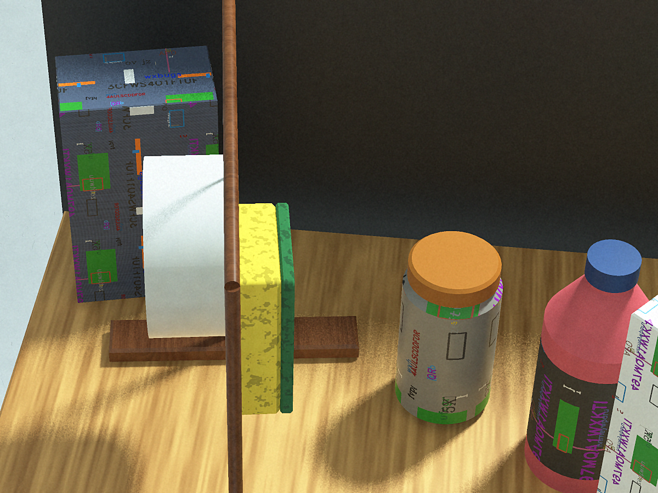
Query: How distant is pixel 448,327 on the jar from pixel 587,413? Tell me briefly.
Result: Roughly 0.095 metres in a straight line.
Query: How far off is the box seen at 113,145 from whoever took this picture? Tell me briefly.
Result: Somewhere near 1.078 metres.
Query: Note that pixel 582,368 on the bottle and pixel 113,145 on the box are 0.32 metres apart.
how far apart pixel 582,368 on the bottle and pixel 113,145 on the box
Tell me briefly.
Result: 0.32 metres
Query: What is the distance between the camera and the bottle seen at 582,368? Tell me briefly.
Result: 0.978 metres.
